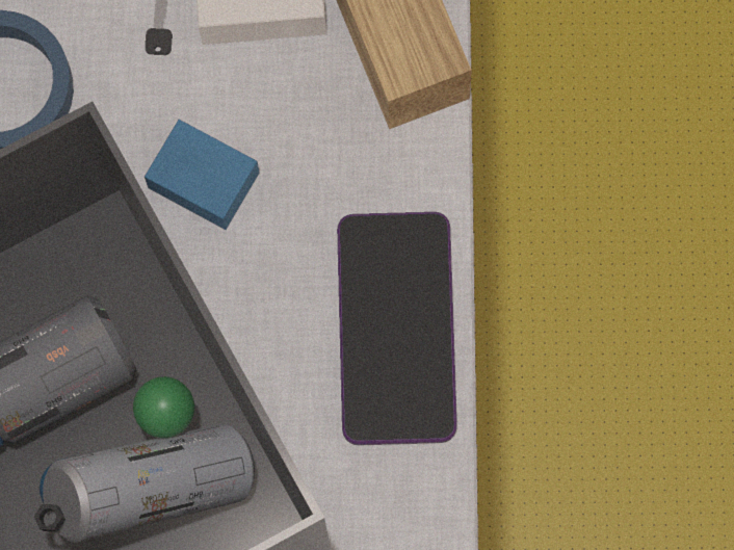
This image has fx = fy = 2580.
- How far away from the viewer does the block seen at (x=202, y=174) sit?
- about 1.74 m
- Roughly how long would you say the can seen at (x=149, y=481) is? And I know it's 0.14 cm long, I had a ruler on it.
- That 0.14 cm doesn't fit this picture. I'd estimate 0.14 m.
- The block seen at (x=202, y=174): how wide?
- about 0.07 m
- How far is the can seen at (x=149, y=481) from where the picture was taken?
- about 1.64 m
